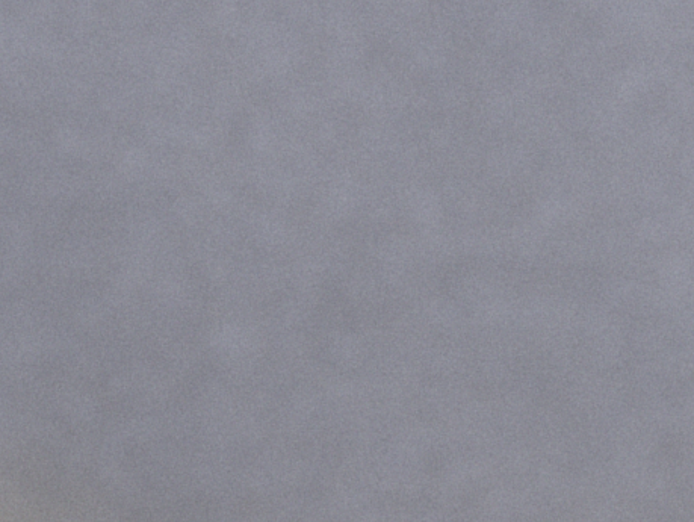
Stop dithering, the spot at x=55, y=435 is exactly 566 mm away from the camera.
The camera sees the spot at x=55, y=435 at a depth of 566 mm.
